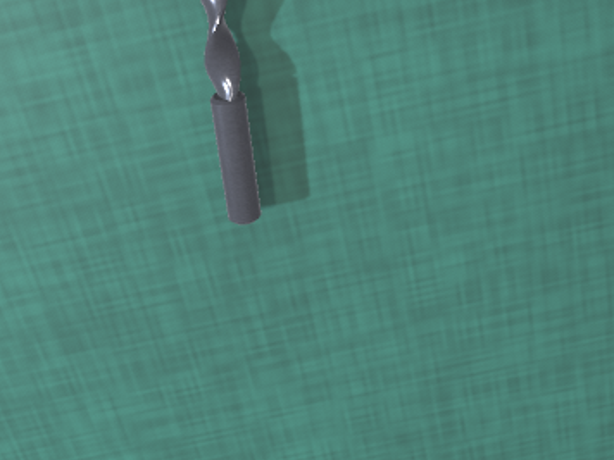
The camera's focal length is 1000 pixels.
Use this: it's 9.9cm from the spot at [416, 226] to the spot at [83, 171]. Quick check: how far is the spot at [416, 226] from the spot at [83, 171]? 9.9cm
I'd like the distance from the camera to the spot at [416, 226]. About 29.9cm
